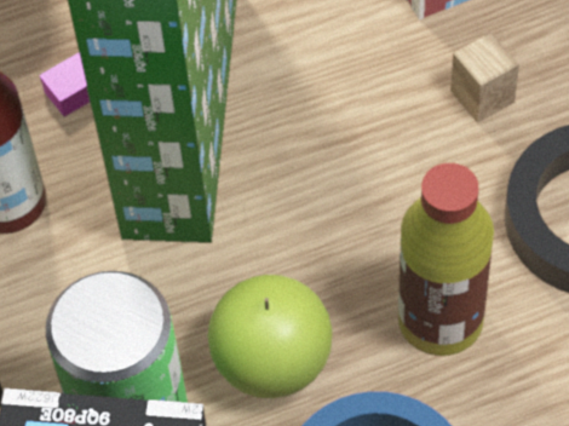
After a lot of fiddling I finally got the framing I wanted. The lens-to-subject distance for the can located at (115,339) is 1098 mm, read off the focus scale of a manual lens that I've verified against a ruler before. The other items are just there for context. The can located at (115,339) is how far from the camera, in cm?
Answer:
109.8 cm
